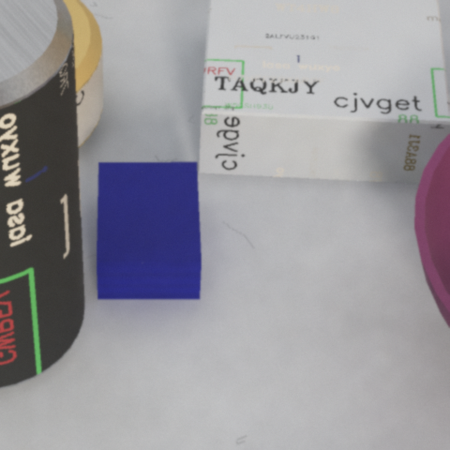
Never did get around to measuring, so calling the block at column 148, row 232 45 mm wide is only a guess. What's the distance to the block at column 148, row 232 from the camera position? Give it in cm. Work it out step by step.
True span ≈ 3.3 cm
Endpoints: (97, 231), (200, 231)
Span in the image = 200 - 97 = 103 px
Focal length ≈ 1460 px
Distance from the camera = focal length * true span / span in the image = 1460 * 3.3 / 103 = 46.8 cm
